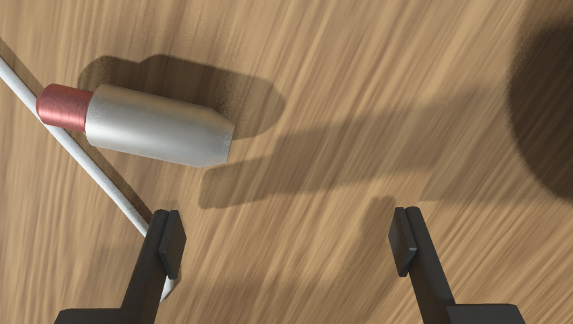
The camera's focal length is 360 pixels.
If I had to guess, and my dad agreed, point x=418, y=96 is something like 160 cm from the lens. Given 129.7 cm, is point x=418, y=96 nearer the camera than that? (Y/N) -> Y.
